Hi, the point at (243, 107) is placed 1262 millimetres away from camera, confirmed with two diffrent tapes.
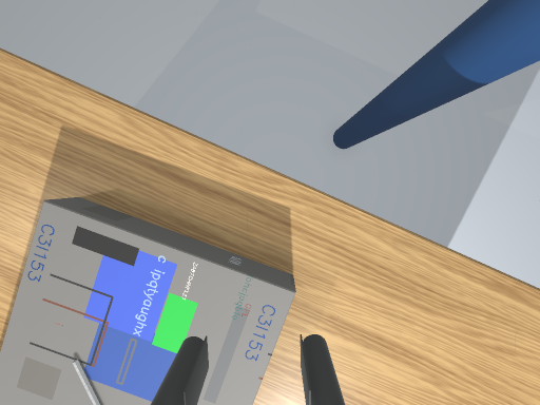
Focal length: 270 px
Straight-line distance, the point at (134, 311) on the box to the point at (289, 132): 1139 millimetres.
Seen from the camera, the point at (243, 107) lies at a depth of 1262 millimetres.
